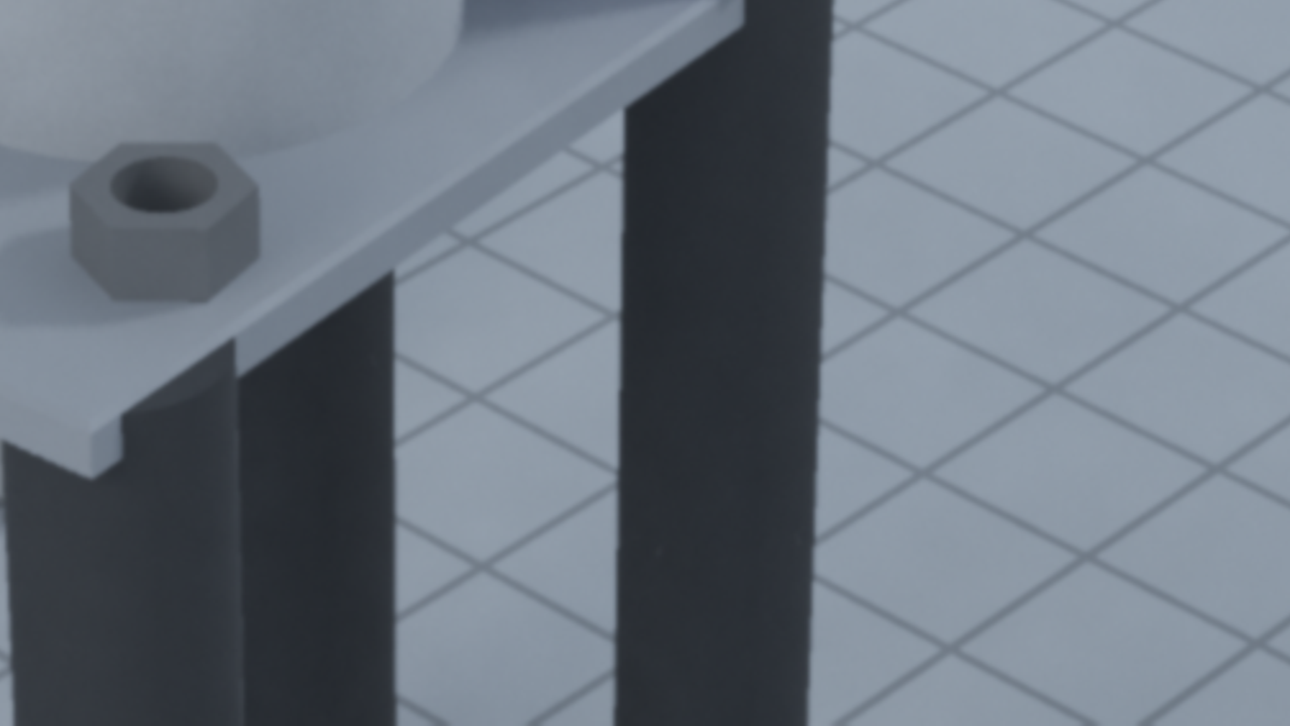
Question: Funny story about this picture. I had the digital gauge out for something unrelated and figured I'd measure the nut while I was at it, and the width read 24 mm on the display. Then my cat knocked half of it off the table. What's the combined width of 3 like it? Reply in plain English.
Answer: It works out to 72 mm.

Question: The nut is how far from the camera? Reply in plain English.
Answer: 769 mm.

